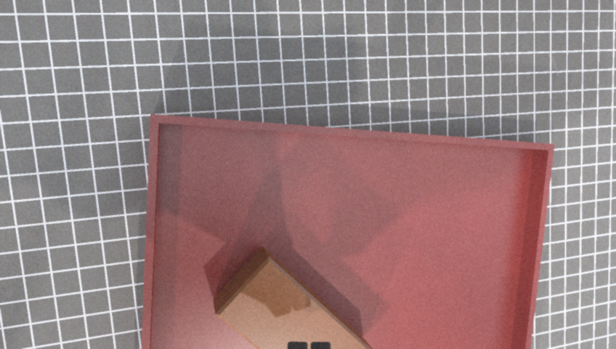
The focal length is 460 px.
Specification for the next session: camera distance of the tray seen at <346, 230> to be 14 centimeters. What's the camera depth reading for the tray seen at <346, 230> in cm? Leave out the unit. 19
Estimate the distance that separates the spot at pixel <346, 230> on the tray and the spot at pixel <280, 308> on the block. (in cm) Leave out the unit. 4.3
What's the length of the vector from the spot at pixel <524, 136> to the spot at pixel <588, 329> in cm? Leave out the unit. 10.8
